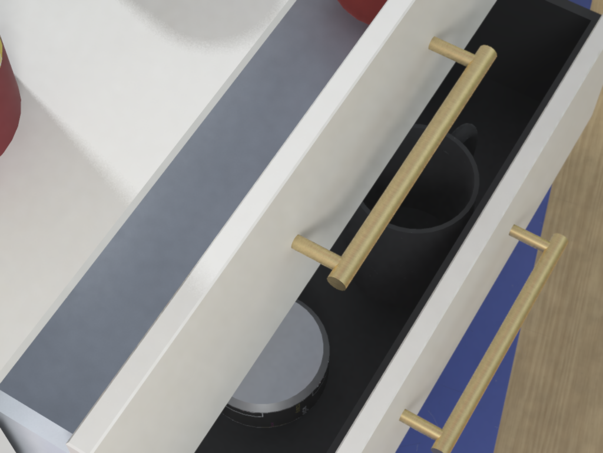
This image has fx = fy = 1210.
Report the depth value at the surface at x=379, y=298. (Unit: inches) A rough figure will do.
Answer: 32 inches
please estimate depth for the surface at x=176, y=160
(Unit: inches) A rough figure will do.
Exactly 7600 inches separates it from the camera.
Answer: 7600 inches can't be right. It looks like about 28 inches.
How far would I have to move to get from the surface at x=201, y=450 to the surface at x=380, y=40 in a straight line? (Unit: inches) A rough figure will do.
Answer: 12 inches
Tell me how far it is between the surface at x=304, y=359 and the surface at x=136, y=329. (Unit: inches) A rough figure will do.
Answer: 6 inches
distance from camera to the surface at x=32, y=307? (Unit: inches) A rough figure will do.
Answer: 20 inches
